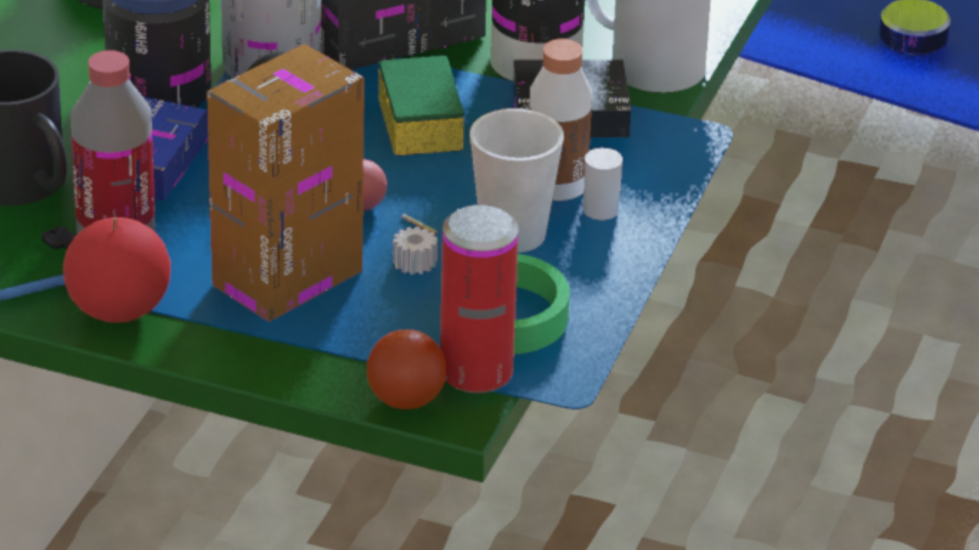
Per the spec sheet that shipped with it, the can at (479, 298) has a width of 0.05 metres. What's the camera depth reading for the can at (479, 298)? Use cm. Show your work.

Actual span: about 5.0 cm (as stated)
Endpoints: (442, 298), (515, 300)
Span in pixels = sqrt((515 - 442)^2 + (300 - 298)^2) = 73 px
Focal length: about 3480 px
Distance from the camera = focal length * actual span / span in pixels = 3480 * 5.0 / 73 = 238.4 cm
